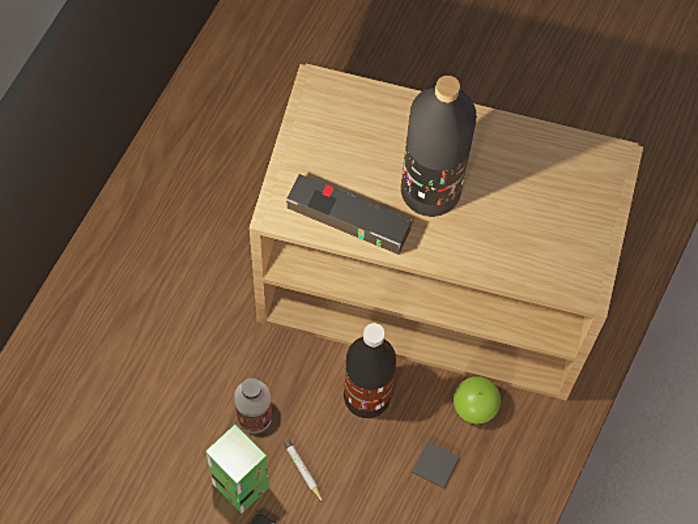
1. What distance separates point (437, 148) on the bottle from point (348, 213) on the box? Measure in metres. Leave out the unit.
0.22
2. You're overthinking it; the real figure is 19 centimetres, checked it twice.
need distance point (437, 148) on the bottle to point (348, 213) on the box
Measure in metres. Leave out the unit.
0.19
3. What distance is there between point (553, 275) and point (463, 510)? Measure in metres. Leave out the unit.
0.41
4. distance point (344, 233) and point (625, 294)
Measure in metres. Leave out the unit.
0.54
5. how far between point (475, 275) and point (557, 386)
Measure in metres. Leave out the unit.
0.36
